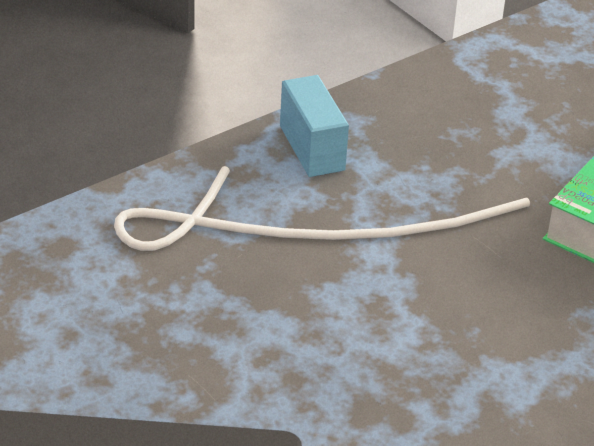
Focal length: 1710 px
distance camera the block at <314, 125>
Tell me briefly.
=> 35.9 inches, roughly.
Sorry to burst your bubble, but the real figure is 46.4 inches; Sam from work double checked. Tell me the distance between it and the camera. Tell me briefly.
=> Depth: 46.4 inches.
